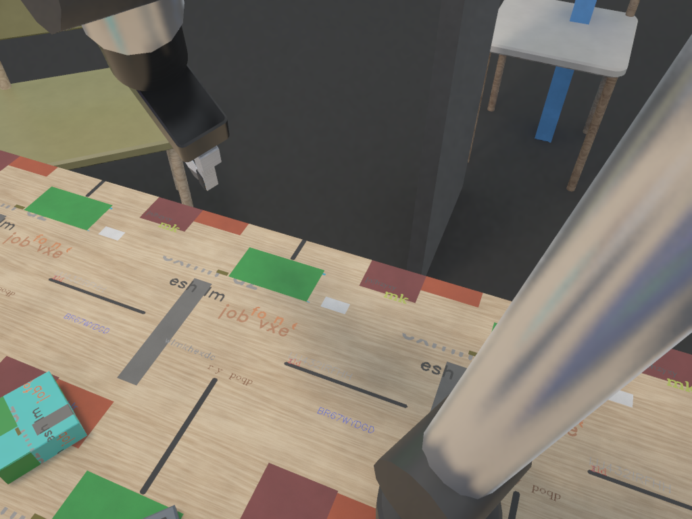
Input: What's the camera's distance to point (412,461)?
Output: approximately 0.429 m
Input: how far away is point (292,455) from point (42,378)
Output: approximately 0.279 m
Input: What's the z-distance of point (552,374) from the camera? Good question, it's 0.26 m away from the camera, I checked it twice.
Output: 0.26 m
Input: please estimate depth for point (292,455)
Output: approximately 0.575 m
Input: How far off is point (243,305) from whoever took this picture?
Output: approximately 0.705 m
